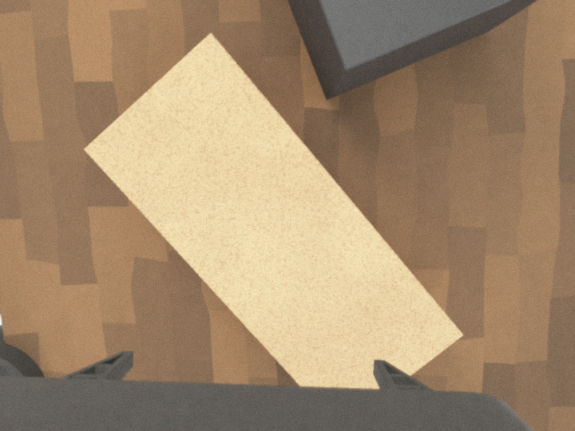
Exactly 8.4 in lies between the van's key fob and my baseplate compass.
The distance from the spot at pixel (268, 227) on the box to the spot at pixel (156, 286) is 5 in.
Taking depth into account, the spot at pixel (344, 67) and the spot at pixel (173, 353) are 9.9 in apart.
